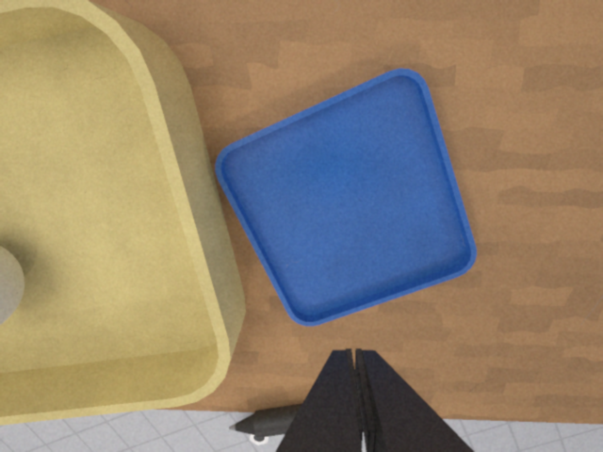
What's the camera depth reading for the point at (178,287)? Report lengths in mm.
217
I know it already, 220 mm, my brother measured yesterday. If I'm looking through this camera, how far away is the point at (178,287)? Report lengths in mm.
220
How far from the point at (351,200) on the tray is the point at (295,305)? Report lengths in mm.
76
